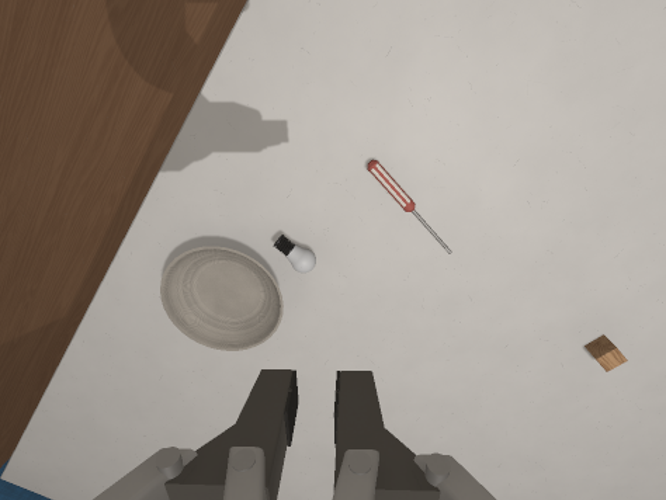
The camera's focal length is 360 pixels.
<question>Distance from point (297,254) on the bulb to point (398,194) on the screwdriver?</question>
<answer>About 0.119 metres.</answer>
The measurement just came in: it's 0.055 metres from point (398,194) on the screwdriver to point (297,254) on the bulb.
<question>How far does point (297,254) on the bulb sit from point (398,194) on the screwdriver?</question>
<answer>I get 0.055 metres.</answer>
